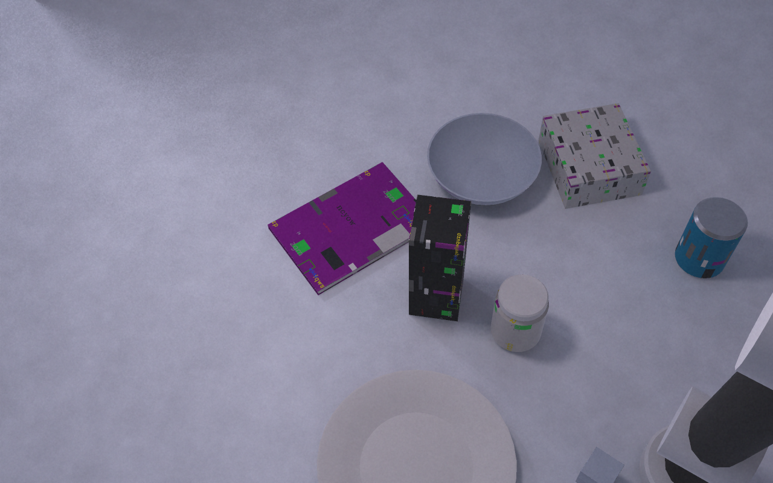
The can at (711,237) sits 118.3 cm from the camera.
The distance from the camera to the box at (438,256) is 110.3 cm.
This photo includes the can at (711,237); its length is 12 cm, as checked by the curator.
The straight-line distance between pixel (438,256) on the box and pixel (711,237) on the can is 37.9 cm.
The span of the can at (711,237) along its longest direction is 12 cm.
